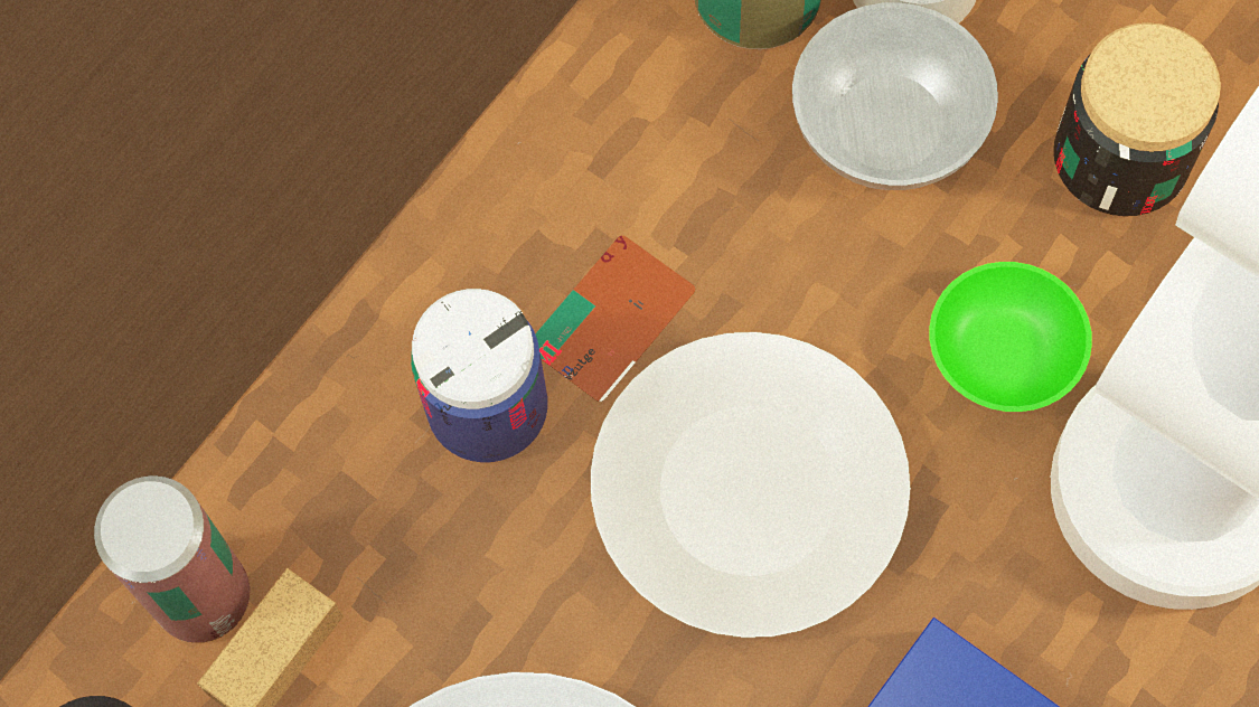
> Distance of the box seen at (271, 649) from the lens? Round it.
117 centimetres
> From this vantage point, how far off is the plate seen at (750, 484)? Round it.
122 centimetres
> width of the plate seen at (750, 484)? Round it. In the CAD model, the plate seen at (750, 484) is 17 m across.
About 17 centimetres, going by the photo. Is 17 m a typo?
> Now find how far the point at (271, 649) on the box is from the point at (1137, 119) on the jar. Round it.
52 centimetres
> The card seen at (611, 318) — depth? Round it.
126 centimetres
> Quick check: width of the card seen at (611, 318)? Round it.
5 centimetres
